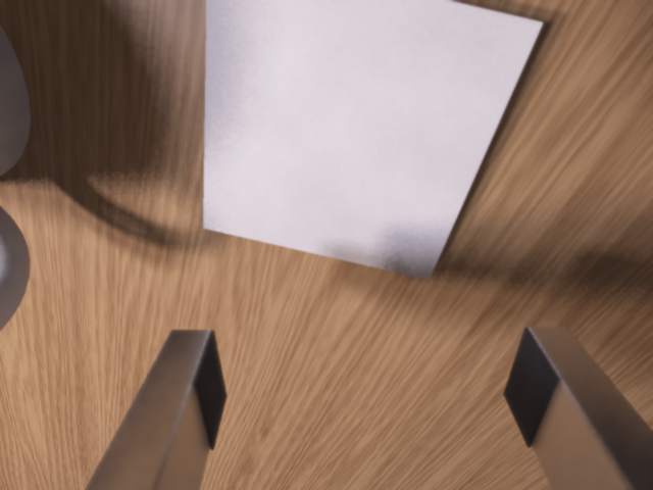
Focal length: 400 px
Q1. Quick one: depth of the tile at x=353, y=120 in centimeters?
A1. 11.1

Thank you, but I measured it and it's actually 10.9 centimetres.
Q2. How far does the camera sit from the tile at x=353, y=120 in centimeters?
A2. 10.9

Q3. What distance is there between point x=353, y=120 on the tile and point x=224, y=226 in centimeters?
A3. 5.5

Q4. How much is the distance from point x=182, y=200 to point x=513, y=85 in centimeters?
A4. 10.6

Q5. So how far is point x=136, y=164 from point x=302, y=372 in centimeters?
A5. 11.1

